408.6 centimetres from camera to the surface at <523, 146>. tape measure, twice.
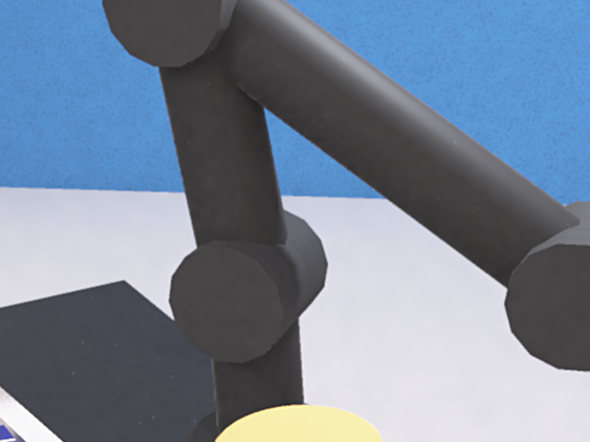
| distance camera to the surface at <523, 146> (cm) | 408.6 |
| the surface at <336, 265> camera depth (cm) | 362.8 |
